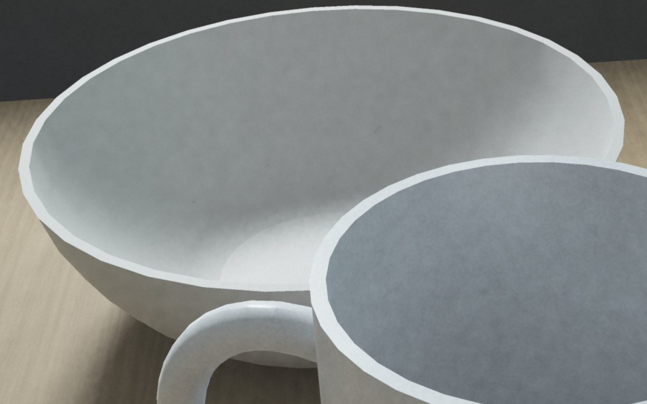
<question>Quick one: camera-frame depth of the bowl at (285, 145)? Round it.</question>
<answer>roughly 44 centimetres</answer>
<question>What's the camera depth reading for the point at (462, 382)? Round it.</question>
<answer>roughly 29 centimetres</answer>
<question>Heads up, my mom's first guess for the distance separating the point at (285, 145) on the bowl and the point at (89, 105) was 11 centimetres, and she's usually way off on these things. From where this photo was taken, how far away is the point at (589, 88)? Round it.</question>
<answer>roughly 38 centimetres</answer>
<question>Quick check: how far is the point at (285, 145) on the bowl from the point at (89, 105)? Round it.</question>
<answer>roughly 7 centimetres</answer>
